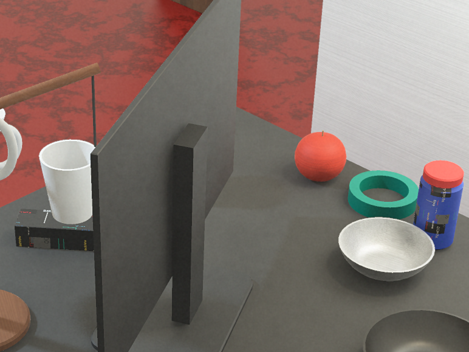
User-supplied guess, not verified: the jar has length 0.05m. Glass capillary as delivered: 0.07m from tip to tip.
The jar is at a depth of 1.57m.
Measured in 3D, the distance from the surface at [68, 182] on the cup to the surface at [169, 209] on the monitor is 0.13m.
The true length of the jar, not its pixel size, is 0.12m.
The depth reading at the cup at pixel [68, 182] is 1.34m.
